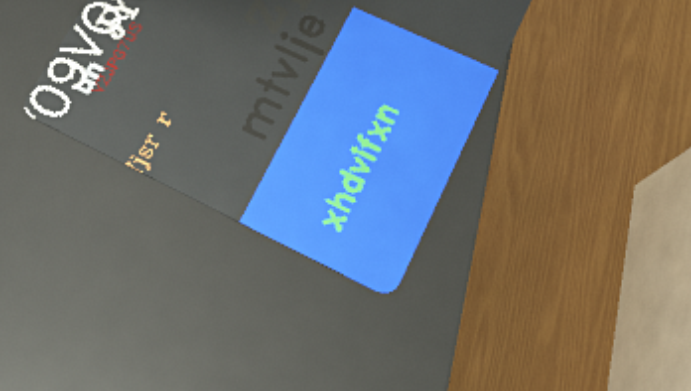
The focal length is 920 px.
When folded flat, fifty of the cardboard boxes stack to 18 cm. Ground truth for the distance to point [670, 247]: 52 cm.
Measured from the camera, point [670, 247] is 52 cm away.
